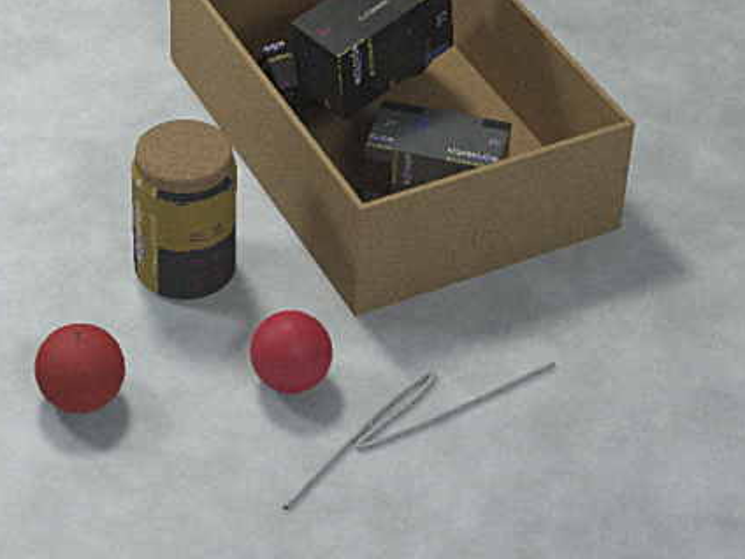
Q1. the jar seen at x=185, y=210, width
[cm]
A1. The jar seen at x=185, y=210 has a width of 9 centimeters.

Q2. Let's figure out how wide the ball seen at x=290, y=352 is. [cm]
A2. For the ball seen at x=290, y=352, the width is 6 centimeters.

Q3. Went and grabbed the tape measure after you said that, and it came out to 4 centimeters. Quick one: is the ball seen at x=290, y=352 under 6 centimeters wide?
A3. Yep

